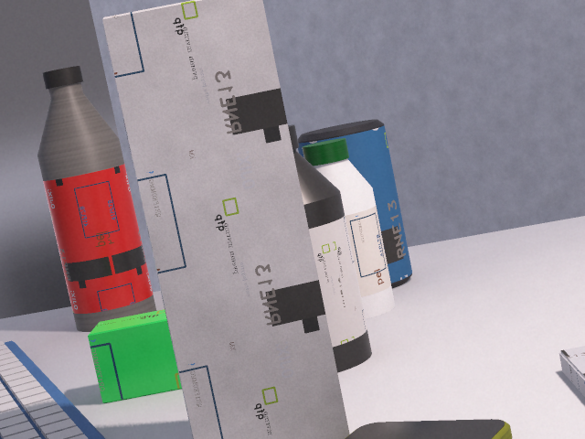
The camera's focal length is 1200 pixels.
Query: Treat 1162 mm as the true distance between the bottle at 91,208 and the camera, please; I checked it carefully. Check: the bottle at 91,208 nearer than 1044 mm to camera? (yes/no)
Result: No
